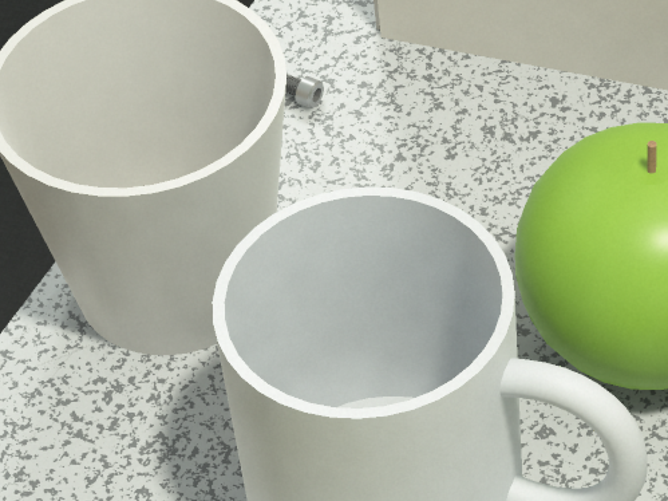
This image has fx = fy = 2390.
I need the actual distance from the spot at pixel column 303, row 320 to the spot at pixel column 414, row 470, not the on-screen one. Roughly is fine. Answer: Approximately 7 centimetres
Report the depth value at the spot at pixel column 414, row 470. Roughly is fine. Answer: Approximately 59 centimetres
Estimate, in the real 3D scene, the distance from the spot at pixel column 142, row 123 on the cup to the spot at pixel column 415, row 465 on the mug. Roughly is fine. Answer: Approximately 18 centimetres
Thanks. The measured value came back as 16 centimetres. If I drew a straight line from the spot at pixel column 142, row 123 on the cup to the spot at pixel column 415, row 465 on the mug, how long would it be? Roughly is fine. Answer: 16 centimetres
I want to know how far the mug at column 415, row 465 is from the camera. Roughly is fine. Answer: Approximately 54 centimetres
